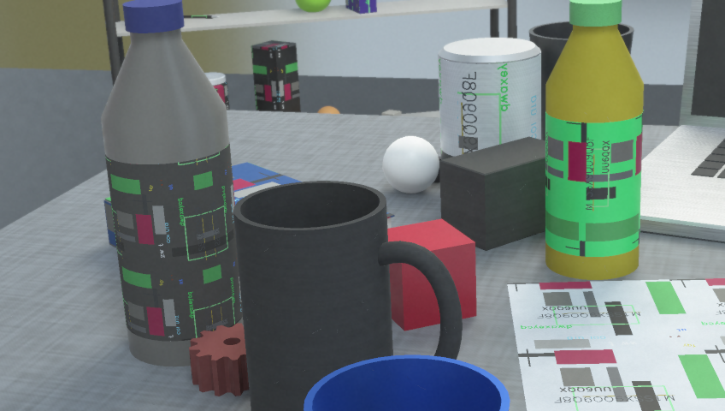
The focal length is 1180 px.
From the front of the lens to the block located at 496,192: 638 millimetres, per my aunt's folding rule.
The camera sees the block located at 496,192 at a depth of 638 millimetres.
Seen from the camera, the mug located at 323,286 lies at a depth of 429 millimetres.
